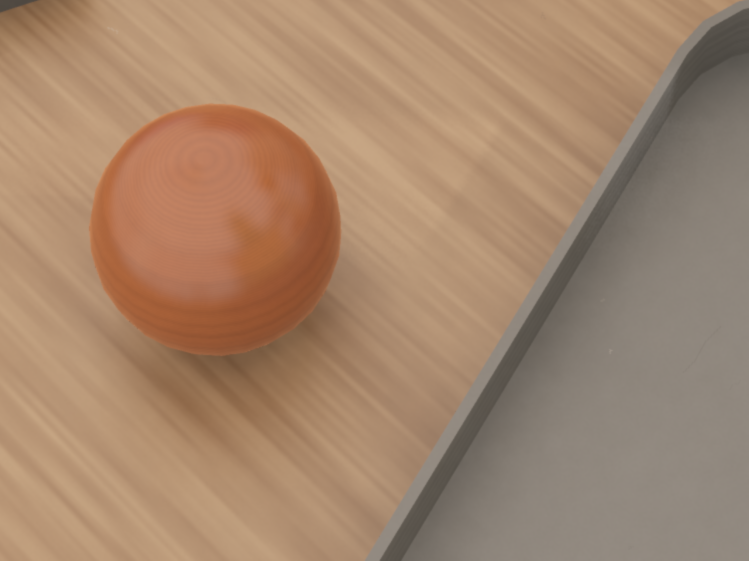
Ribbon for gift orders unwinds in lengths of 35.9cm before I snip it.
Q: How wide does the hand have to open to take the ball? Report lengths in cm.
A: roughly 5.5cm
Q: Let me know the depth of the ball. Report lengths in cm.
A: roughly 38.8cm
